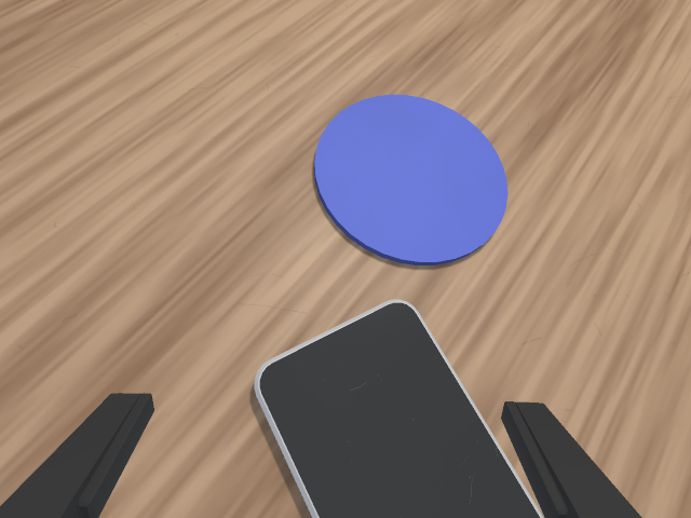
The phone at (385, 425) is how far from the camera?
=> 170 mm
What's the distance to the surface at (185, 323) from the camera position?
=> 181 mm
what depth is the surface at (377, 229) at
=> 208 mm
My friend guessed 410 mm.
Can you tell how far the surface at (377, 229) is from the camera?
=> 208 mm
